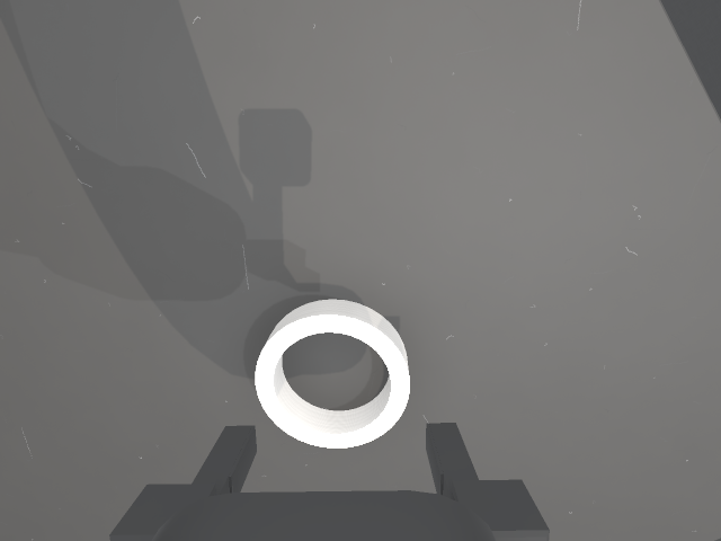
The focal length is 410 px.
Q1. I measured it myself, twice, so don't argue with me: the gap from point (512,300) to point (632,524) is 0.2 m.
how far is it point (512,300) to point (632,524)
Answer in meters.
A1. 0.2 m

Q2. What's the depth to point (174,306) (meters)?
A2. 0.251 m

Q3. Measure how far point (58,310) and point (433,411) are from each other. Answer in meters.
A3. 0.247 m

